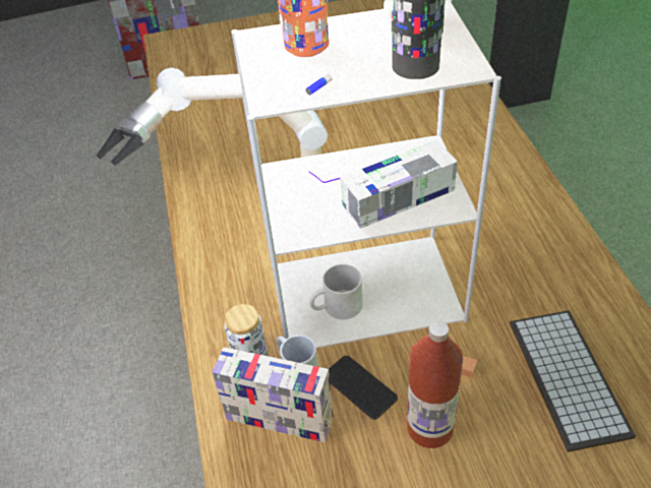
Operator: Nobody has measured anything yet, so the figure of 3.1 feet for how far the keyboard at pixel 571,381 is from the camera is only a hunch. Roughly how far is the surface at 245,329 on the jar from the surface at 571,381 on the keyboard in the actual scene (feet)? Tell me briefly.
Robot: roughly 2.1 feet
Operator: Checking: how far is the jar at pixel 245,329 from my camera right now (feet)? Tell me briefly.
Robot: 4.5 feet, roughly.
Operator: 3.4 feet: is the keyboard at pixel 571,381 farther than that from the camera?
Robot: yes
